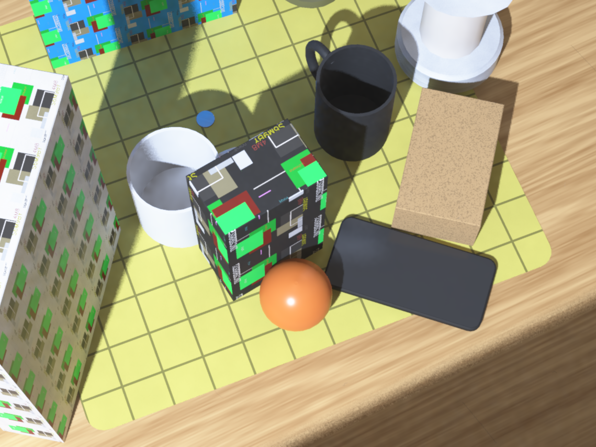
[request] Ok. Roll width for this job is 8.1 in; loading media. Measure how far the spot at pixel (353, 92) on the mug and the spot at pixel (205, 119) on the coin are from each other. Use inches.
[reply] 5.9 in.
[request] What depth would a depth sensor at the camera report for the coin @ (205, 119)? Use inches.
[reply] 49 in.
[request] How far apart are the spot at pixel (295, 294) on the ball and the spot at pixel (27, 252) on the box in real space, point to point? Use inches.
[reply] 11.6 in.
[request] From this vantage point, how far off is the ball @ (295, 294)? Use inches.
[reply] 43.8 in.
